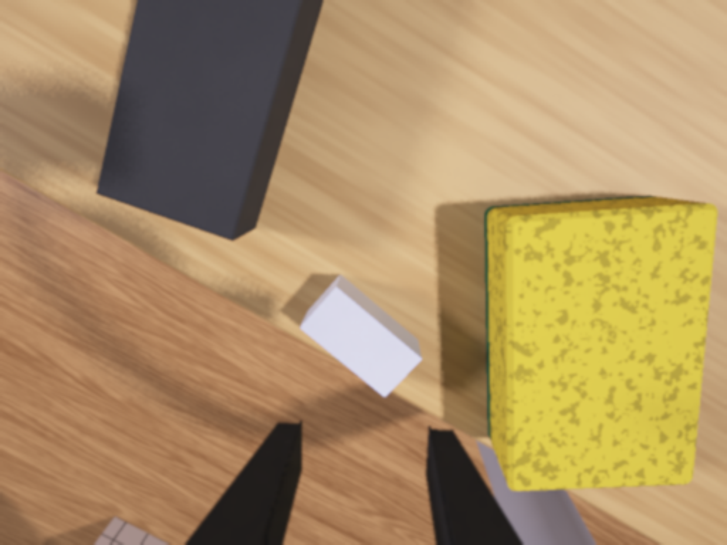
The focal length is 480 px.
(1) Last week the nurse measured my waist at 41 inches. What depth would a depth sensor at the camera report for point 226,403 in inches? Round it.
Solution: about 41 inches
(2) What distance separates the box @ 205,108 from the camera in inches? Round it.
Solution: about 7 inches
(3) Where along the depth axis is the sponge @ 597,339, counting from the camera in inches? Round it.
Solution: about 7 inches
